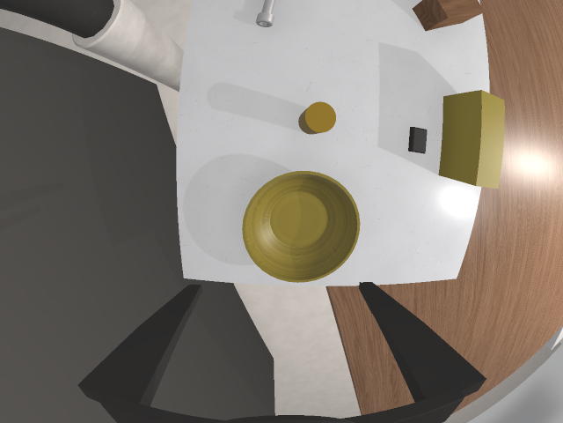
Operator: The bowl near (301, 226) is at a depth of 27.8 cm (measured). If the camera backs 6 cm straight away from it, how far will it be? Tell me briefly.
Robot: It works out to 33.8 cm.
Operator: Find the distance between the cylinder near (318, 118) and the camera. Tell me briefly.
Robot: Seen from the camera, the cylinder near (318, 118) lies at a depth of 19.8 cm.
